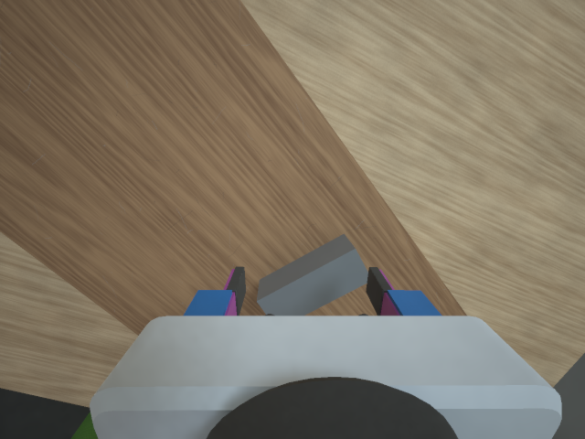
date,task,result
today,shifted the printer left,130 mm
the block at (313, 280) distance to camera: 171 mm
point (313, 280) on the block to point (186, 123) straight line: 141 mm
